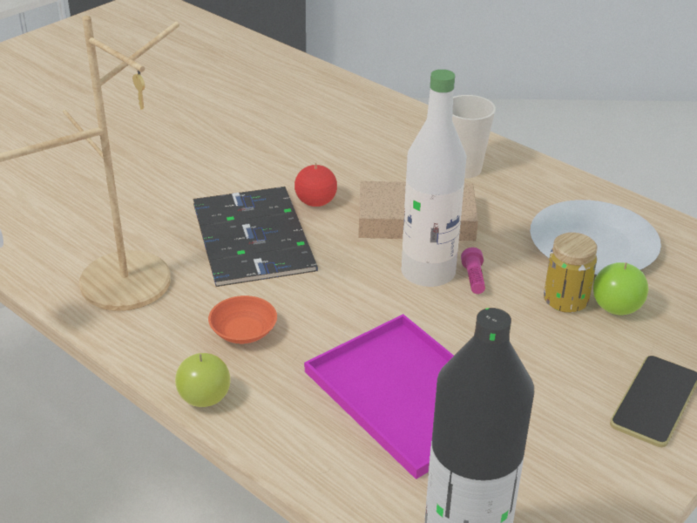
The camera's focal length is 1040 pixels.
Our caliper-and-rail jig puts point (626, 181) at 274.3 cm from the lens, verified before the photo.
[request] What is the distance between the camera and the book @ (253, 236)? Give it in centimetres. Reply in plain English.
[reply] That's 121.9 cm.
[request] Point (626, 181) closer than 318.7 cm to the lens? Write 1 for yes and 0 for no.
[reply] 1
